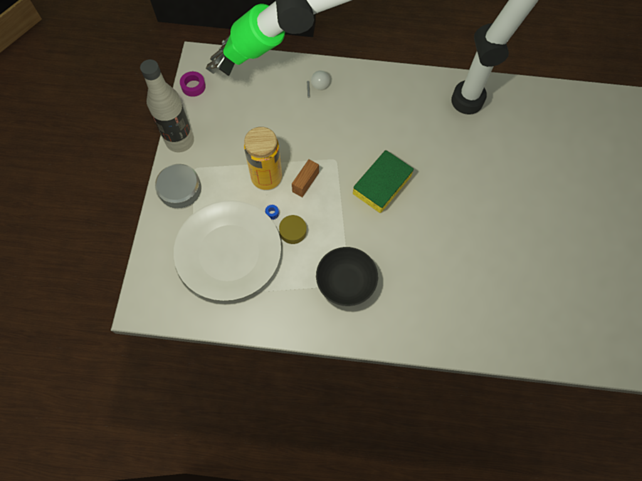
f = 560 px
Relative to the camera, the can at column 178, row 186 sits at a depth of 107.8 cm.
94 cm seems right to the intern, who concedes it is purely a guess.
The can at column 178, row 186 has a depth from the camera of 107.8 cm.
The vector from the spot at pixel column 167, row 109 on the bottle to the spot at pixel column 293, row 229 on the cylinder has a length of 31.7 cm.
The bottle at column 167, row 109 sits 101.5 cm from the camera.
